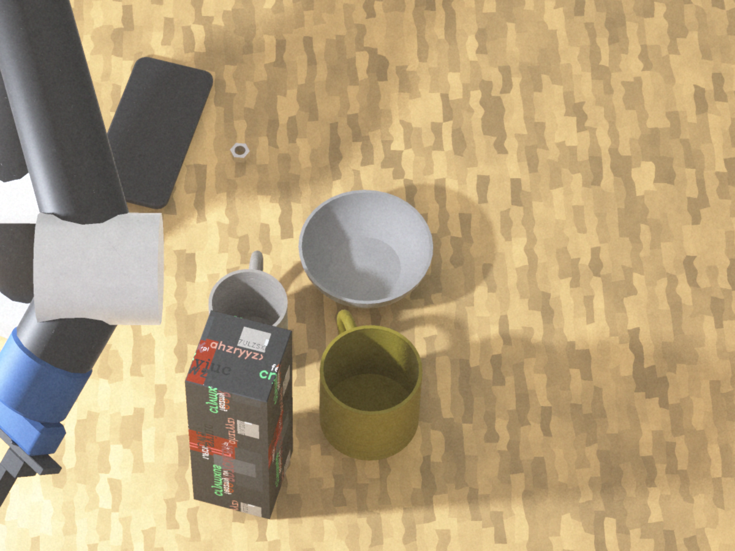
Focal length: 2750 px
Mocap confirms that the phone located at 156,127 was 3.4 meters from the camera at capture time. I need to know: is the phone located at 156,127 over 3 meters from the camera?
yes
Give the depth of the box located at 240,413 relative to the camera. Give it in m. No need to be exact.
2.9 meters
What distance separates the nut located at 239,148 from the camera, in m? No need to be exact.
3.4 meters
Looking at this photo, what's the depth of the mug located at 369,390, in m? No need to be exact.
3.2 meters
